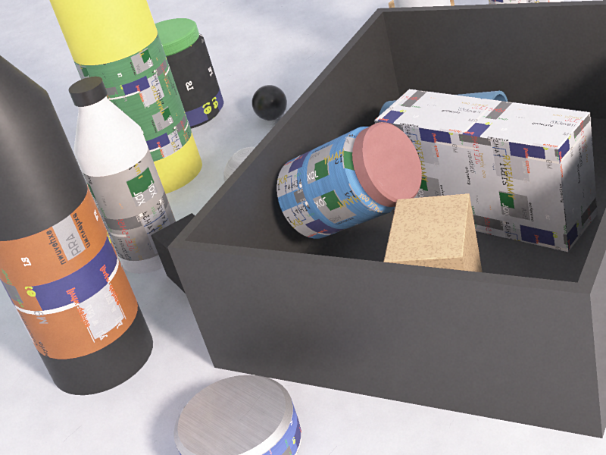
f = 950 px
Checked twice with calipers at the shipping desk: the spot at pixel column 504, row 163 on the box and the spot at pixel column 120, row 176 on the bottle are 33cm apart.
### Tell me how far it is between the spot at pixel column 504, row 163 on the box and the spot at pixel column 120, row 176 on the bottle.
Straight line: 33cm.

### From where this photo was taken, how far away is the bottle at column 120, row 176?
Depth: 83.4cm.

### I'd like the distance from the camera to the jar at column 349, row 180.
72.6cm.

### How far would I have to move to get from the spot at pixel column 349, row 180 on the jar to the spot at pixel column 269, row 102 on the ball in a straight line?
It comes to 35.7cm.

